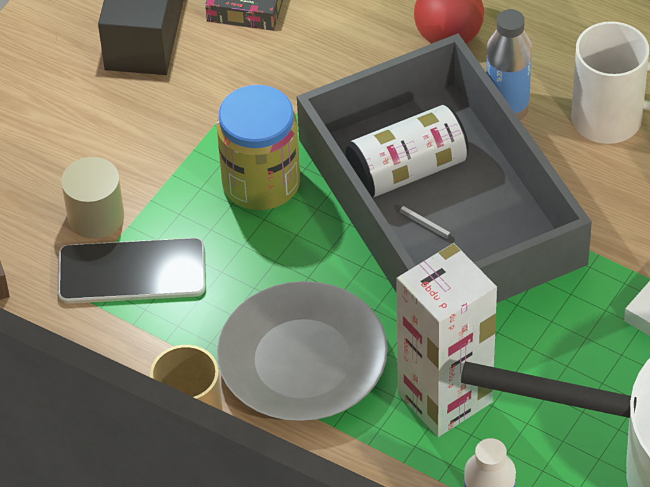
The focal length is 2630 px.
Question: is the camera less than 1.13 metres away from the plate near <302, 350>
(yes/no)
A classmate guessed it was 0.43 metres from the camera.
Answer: No.

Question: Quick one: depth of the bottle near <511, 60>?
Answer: Roughly 2.86 metres from the viewpoint.

